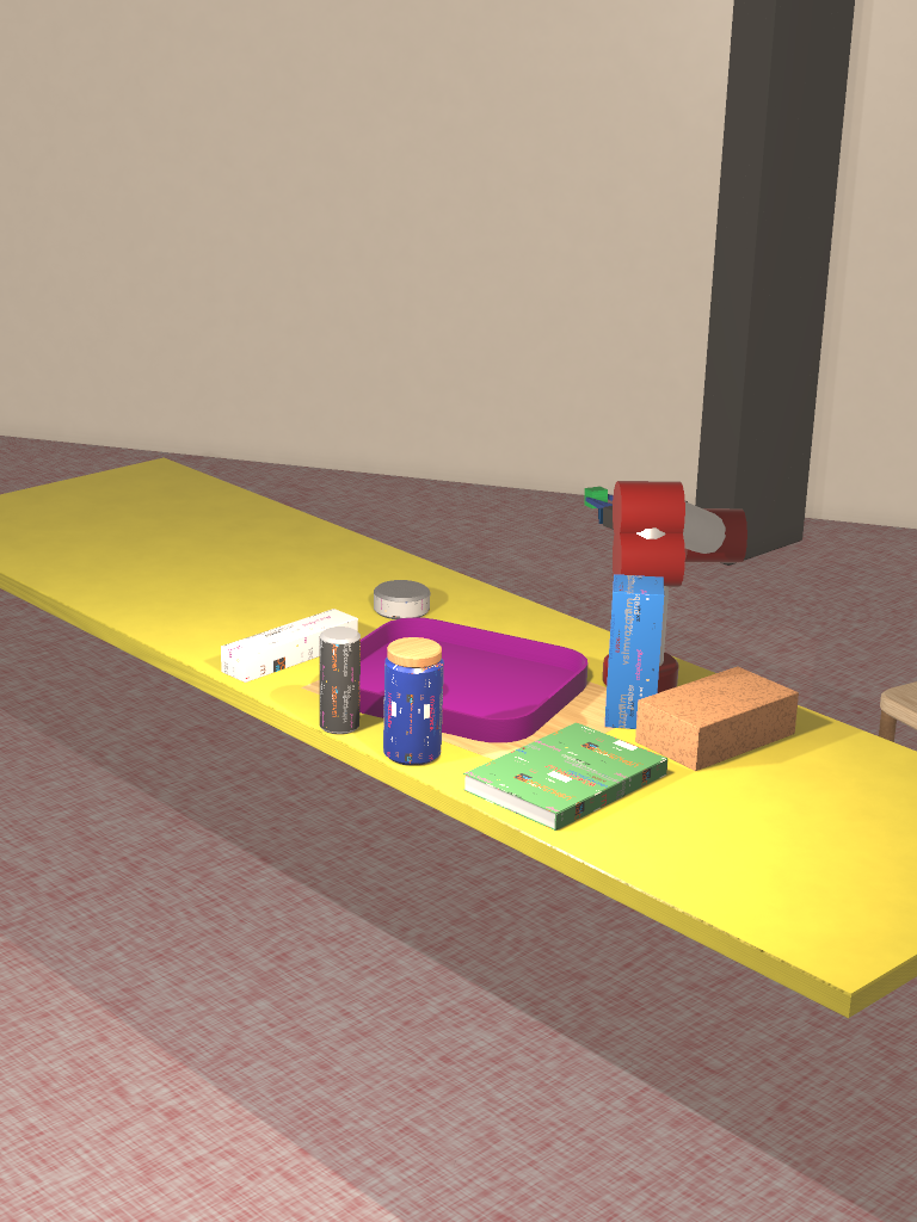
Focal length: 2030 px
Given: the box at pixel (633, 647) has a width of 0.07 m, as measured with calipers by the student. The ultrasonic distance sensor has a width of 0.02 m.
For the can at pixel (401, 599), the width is 0.09 m.
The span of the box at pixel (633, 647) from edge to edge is 0.07 m.
